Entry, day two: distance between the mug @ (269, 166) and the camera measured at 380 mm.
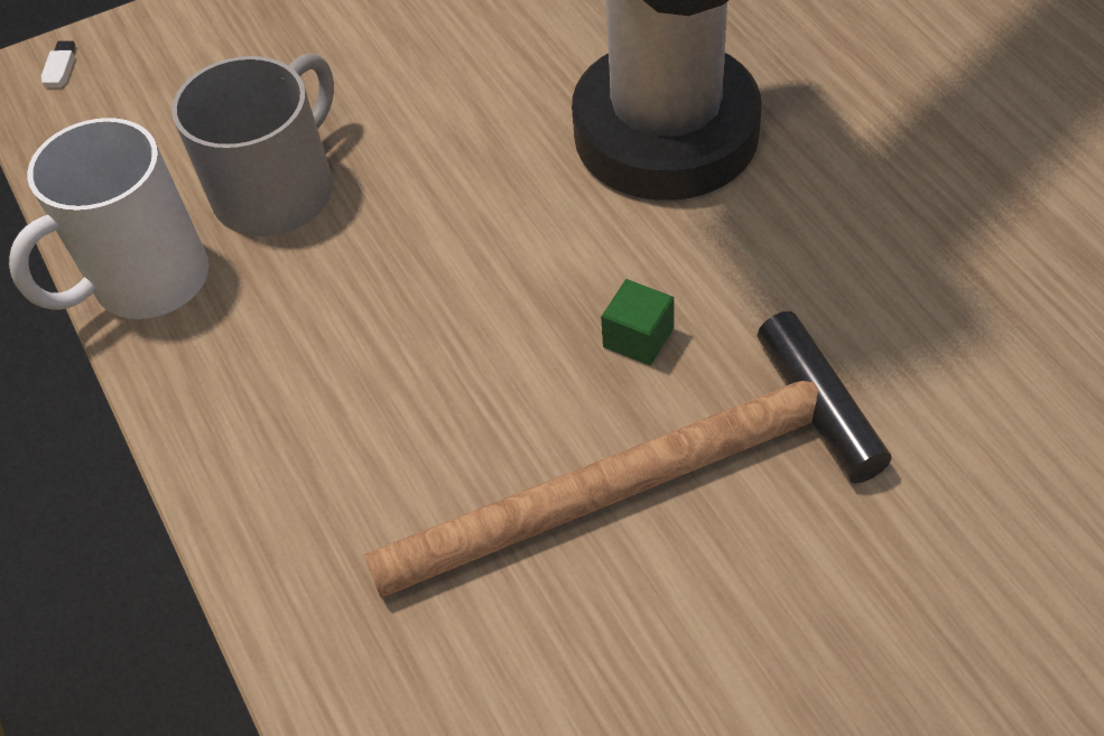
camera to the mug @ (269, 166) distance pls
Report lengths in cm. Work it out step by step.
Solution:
Distance ≈ 38.0 cm, as given
Answer: 38.0 cm
